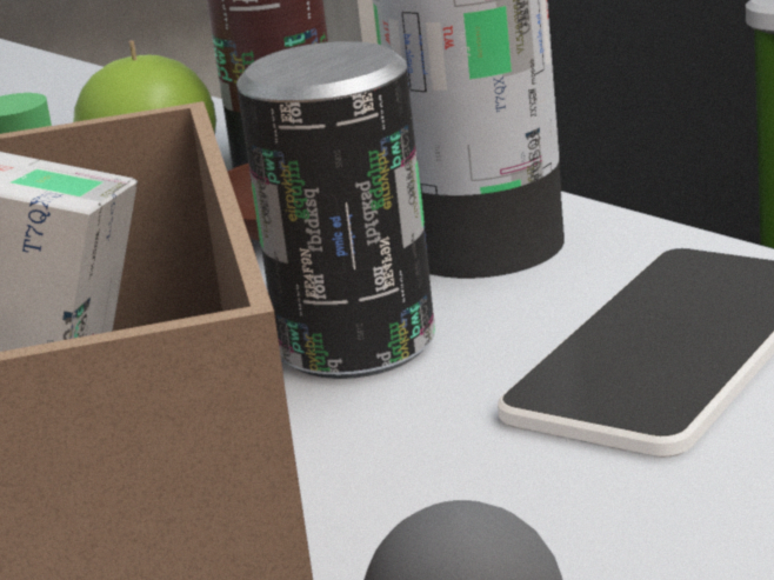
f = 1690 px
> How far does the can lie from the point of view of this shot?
64.1 centimeters
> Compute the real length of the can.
13.3 centimeters
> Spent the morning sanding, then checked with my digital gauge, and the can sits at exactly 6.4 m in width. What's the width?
I think there's been a mix-up: it looks like 6.4 centimeters, not 6.4 m.
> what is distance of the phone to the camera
64.7 centimeters
